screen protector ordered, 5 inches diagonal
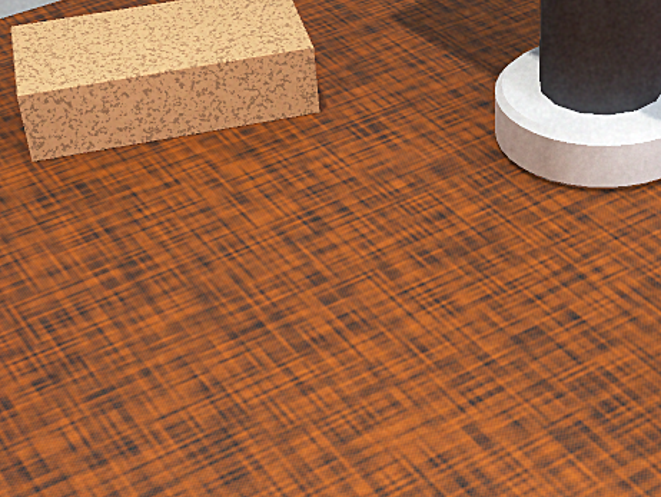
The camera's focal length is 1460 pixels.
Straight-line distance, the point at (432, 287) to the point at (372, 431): 4.4 inches.
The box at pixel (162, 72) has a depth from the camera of 33.9 inches.
